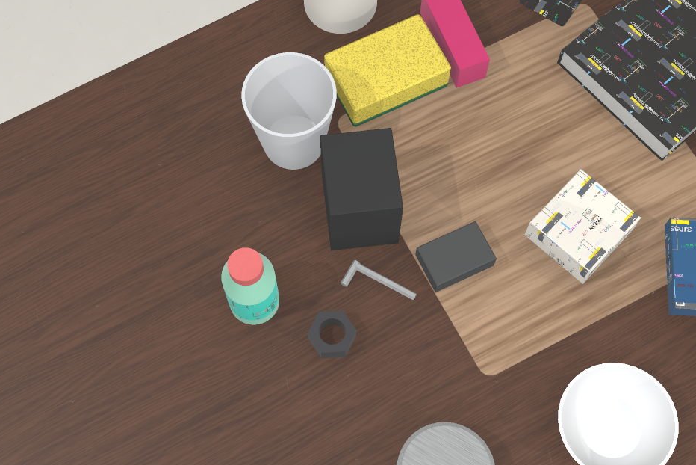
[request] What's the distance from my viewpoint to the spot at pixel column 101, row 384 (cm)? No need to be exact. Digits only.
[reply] 99
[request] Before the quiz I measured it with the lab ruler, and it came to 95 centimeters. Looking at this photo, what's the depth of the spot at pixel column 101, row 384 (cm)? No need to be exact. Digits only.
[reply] 95
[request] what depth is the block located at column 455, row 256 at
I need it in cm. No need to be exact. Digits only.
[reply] 97
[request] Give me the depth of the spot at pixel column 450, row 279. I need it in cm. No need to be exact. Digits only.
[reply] 96
